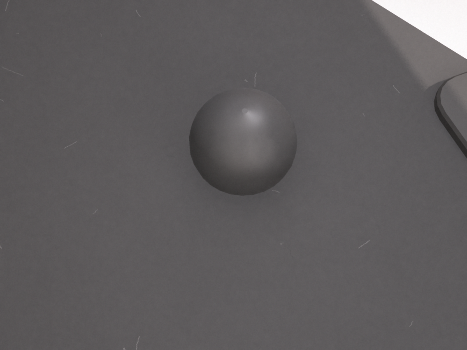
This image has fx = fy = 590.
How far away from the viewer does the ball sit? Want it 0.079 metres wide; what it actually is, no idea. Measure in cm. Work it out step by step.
Real size: about 6.4 cm
Opposite edges: (189, 141), (297, 141)
Size in pixels = 297 - 189 = 108 px
Depth = focal length * real size / size in pixels = 590 * 6.4 / 108 = 35.0 cm
